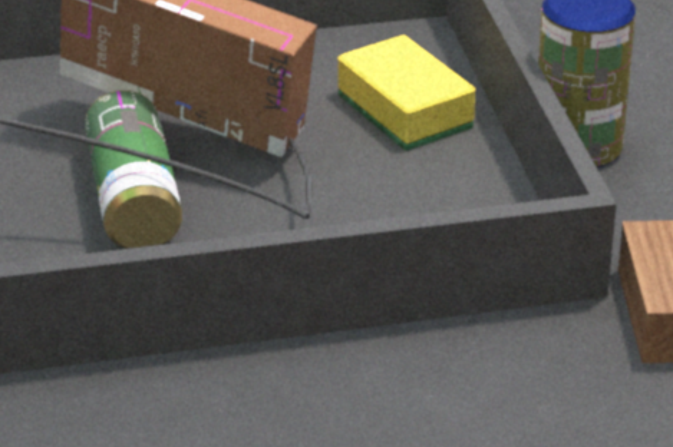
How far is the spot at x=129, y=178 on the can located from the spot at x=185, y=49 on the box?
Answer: about 0.1 metres
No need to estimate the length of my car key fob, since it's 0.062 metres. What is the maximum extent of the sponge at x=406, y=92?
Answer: about 0.1 metres
